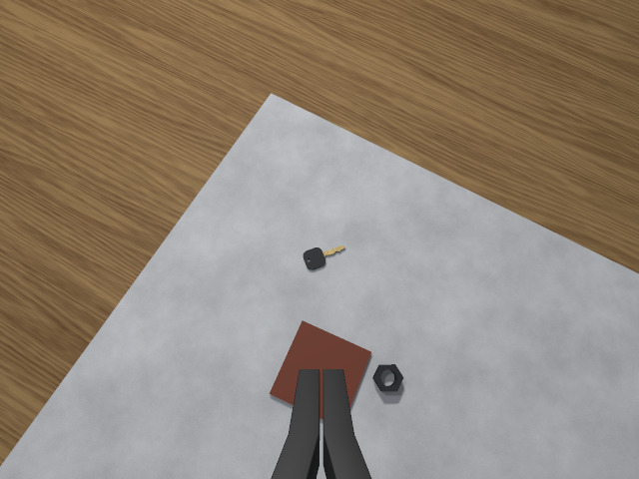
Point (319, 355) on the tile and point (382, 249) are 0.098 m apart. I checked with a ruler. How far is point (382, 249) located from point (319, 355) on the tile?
0.098 m
